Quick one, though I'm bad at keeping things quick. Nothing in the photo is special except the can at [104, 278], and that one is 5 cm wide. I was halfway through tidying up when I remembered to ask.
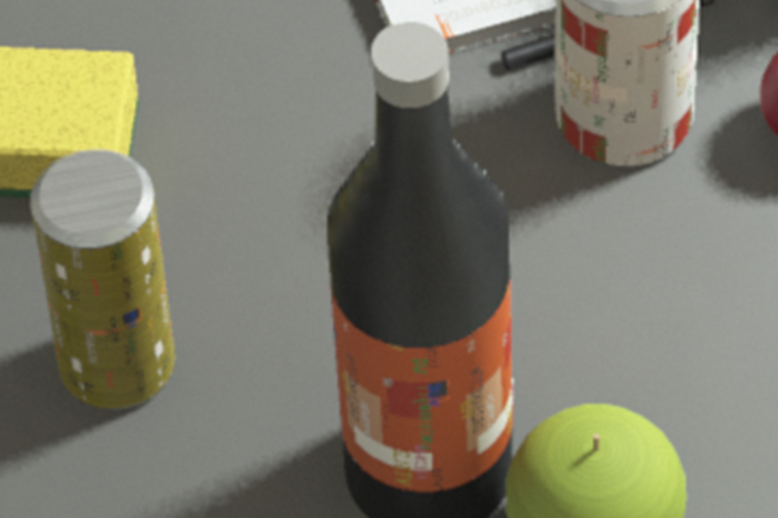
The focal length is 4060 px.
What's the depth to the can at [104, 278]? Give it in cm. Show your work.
Real size ≈ 5.0 cm, as given
Edges: (47, 287), (162, 271)
Apparent size = √((162 - 47)² + (287 - 271)²) = 116 px
Distance from the camera = focal length · real size / apparent size = 4060 · 5.0 / 116 = 175.0 cm
